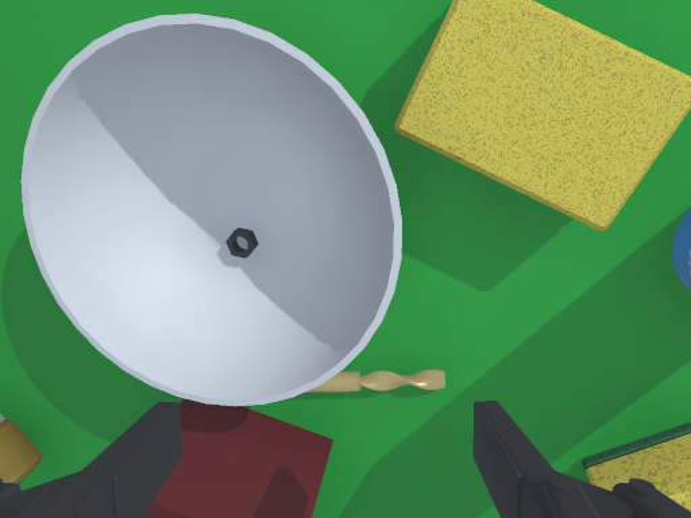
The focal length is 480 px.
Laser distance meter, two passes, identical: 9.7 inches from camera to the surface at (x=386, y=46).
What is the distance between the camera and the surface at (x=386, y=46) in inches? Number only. 9.7
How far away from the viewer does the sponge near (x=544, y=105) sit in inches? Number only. 8.2
